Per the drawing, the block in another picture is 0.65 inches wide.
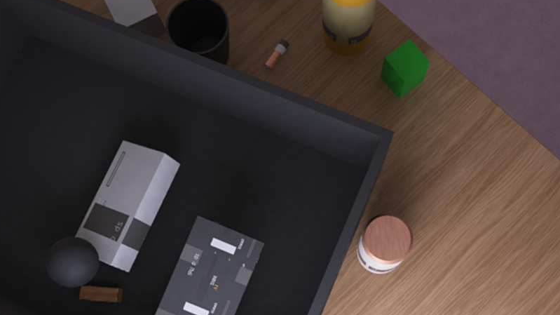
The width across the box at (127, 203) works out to 3.6 inches.
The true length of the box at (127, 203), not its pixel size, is 6.6 inches.
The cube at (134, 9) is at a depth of 37.5 inches.
